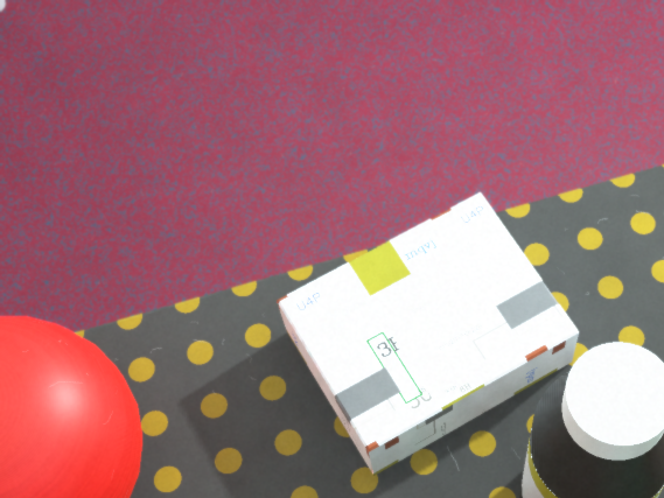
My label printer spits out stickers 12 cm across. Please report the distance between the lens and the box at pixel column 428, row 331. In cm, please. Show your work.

Actual size ≈ 8.7 cm
Endpoints: (322, 390), (533, 268)
Size in the image = √((533 - 322)² + (390 - 268)²) = 244 px
Focal length ≈ 1160 px
Depth = focal length × actual size / size in the image = 1160 × 8.7 / 244 = 41.4 cm
